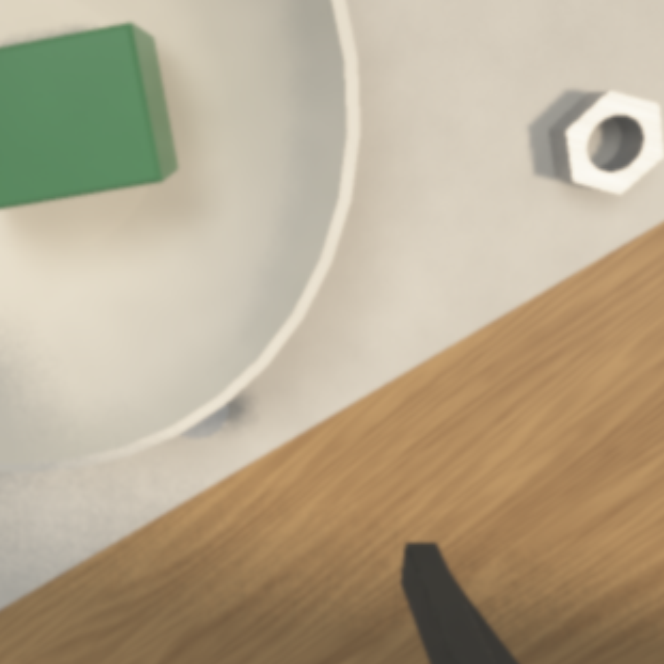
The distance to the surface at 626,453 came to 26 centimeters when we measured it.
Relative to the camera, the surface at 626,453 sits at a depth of 26 centimeters.
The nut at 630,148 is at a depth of 21.8 centimeters.
